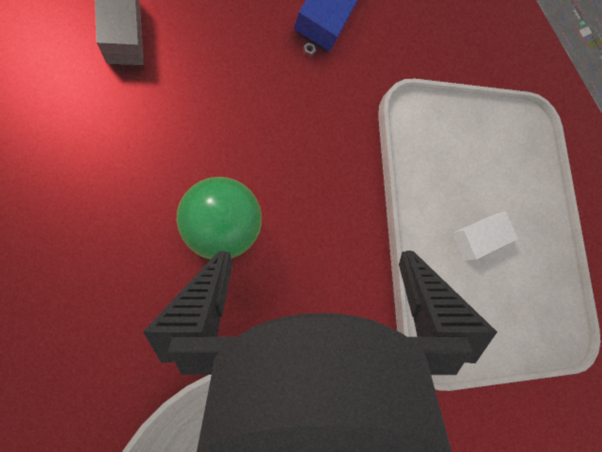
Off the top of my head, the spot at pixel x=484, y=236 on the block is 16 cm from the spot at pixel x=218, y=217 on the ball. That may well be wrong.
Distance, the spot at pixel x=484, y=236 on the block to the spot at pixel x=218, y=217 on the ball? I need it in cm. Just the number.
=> 23
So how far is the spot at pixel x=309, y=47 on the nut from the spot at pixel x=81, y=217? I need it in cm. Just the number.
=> 23.4
